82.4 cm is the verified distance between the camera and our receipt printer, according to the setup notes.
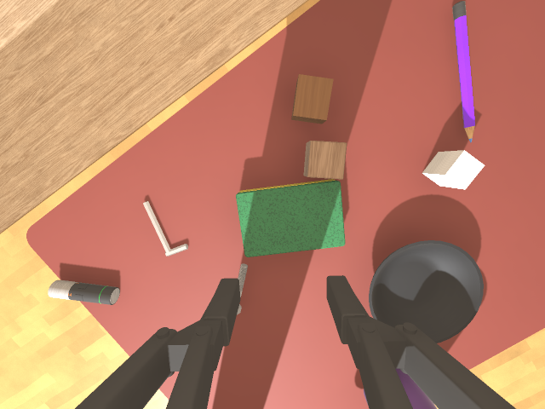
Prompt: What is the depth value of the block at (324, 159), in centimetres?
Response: 21.9 cm

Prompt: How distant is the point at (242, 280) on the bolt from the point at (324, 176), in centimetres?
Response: 14 cm

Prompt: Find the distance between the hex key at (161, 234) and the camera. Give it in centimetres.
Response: 26.1 cm

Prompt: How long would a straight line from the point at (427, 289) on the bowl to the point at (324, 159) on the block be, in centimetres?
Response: 18.8 cm

